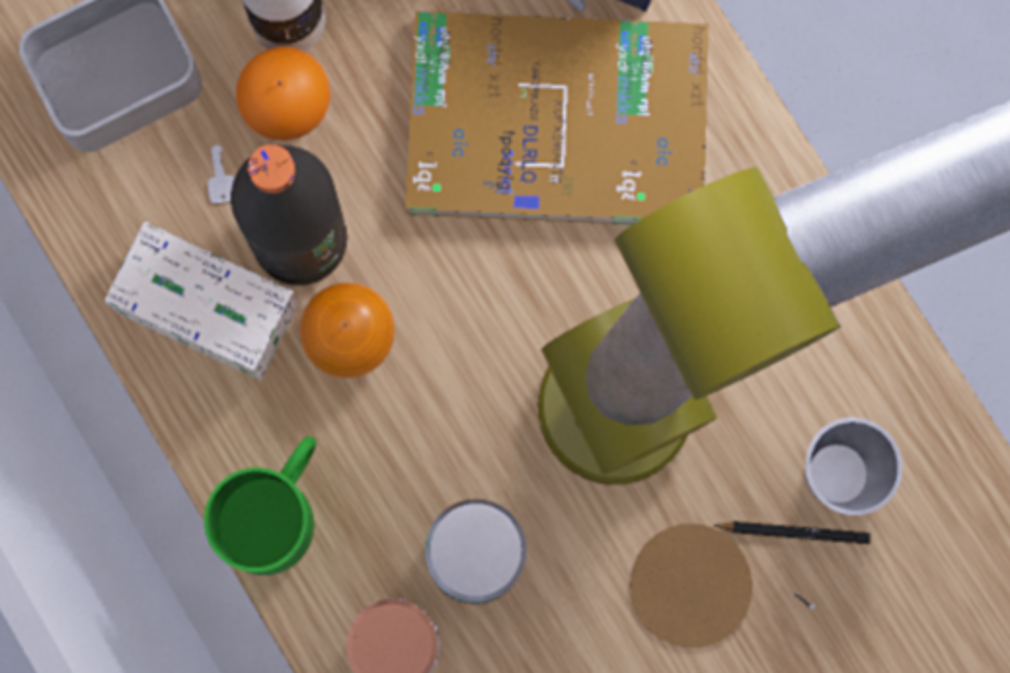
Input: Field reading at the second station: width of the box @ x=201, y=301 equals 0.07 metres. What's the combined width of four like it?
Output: That would be 0.28 metres.
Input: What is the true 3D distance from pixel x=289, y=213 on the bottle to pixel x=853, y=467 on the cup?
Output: It comes to 0.51 metres.
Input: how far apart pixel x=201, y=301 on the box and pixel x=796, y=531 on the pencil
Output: I get 0.5 metres.
